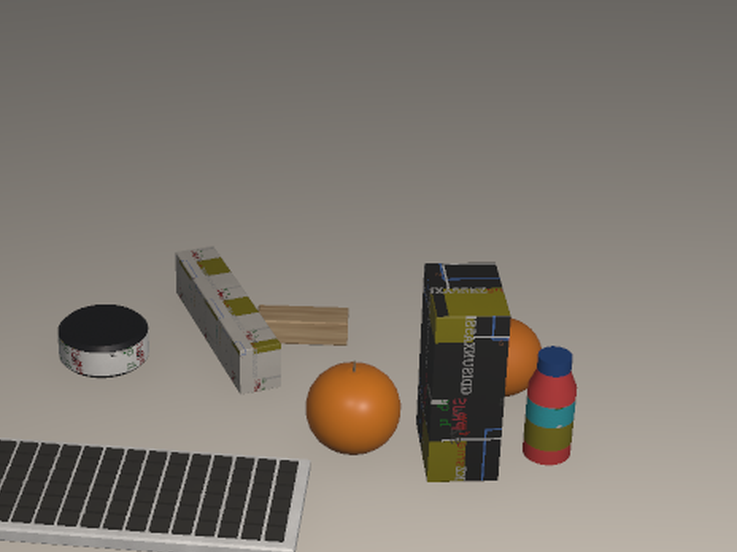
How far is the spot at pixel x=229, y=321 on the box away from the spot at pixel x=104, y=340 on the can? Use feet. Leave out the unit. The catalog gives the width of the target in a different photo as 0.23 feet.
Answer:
0.4
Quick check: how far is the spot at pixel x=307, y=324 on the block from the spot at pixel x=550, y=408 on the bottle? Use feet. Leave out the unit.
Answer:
0.9
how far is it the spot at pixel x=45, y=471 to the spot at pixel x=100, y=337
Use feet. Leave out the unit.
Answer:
0.6
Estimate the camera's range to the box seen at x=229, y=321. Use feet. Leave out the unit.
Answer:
5.8
